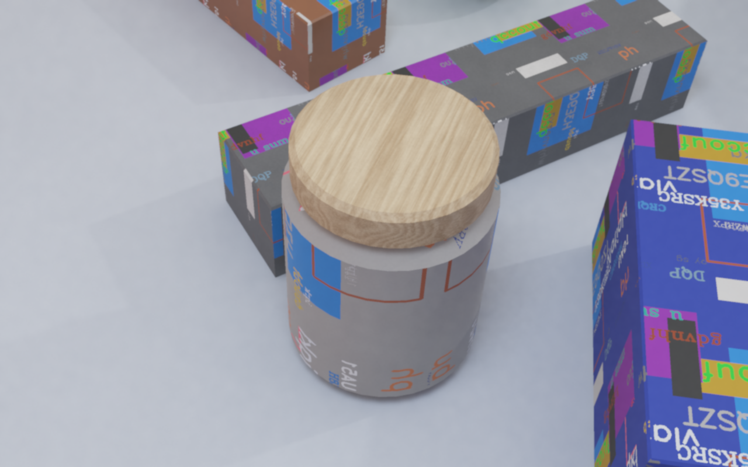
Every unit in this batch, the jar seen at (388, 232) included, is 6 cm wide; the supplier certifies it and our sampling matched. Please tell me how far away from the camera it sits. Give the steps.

Real size = 6.0 cm, as given
Opposite edges: (284, 235), (493, 235)
Size in pixels = 493 - 284 = 209 px
Focal length ~ 980 px
Depth = focal length * real size / size in pixels = 980 * 6.0 / 209 = 28.1 cm
